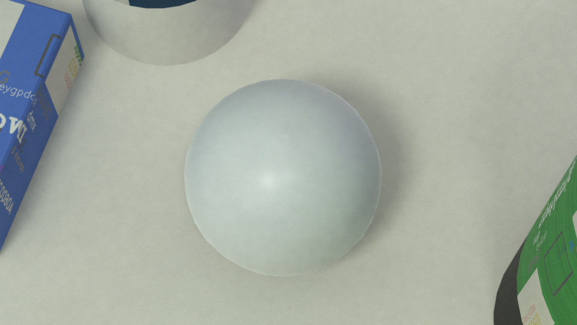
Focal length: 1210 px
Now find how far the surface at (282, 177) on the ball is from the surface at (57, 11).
I get 102mm.

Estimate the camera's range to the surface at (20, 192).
392mm or so.

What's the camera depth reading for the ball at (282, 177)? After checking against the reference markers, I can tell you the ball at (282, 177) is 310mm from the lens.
The depth is 310mm.

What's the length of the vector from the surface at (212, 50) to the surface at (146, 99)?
26mm

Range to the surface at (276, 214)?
312mm from the camera.

